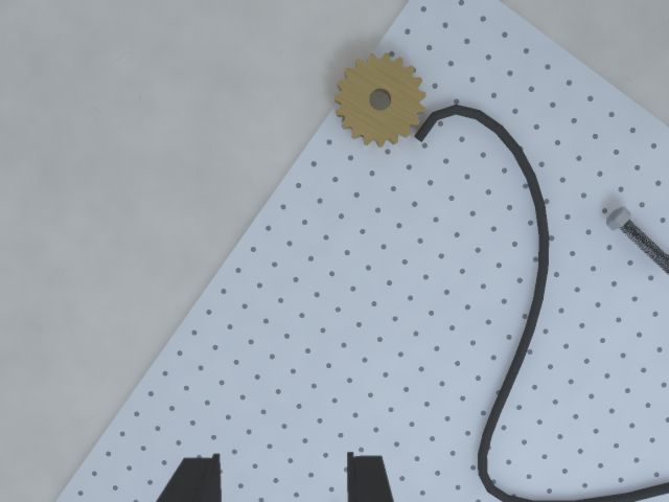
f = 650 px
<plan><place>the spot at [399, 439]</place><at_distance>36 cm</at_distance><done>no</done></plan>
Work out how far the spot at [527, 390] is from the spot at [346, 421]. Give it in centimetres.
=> 10.9 cm
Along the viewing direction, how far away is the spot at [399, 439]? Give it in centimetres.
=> 38.7 cm
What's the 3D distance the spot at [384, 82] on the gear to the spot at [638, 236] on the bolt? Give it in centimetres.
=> 16.8 cm
